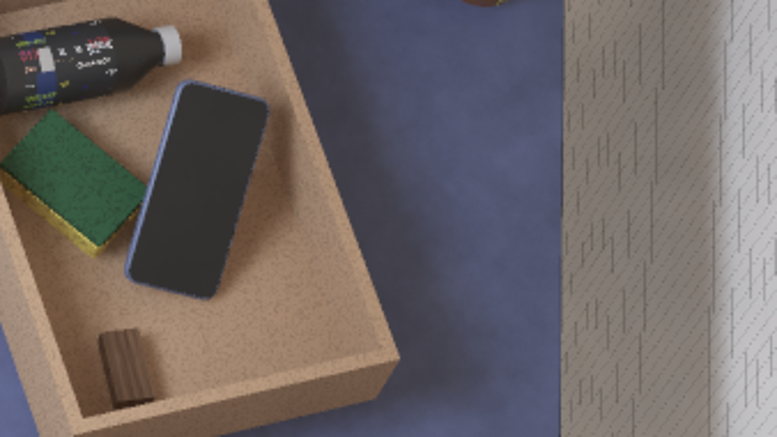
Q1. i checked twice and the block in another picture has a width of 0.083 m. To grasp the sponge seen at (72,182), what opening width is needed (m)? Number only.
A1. 0.07

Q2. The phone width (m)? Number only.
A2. 0.08

